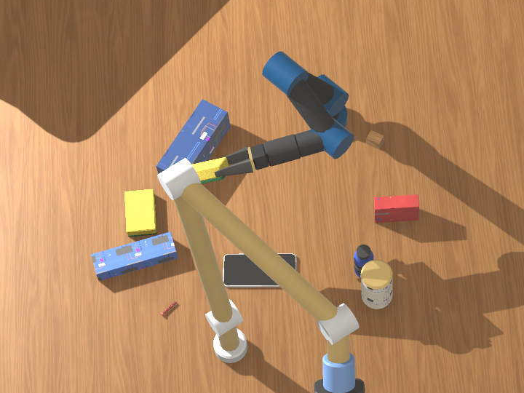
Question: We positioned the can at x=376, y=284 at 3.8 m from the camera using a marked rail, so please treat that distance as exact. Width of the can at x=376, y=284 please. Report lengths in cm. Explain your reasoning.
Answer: Depth ≈ 380.0 cm (as stated)
Edge pixels: (361, 284), (391, 284)
Size in the image = 391 - 361 = 30 px
Focal length ≈ 1850 px
Physical size = depth · size in the image / focal length = 380.0 · 30 / 1850 = 6.2 cm
